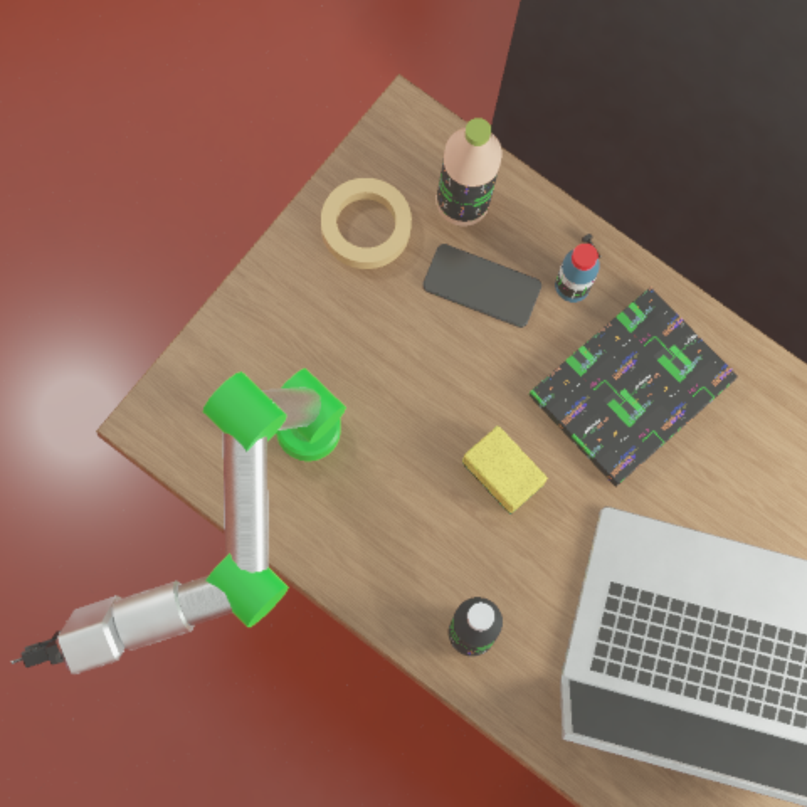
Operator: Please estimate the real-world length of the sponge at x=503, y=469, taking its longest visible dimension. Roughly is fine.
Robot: 0.1 m
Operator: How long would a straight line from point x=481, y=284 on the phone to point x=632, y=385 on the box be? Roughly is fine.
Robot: 0.2 m
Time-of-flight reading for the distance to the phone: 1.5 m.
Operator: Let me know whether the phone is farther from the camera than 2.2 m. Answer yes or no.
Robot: no
